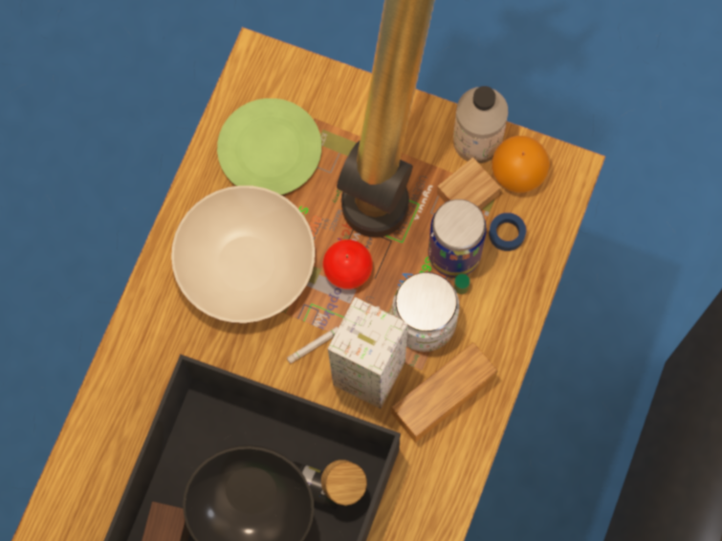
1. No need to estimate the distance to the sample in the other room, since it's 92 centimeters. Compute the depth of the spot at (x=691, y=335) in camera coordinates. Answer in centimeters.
274cm, roughly.
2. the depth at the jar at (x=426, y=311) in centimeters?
Depth: 202cm.
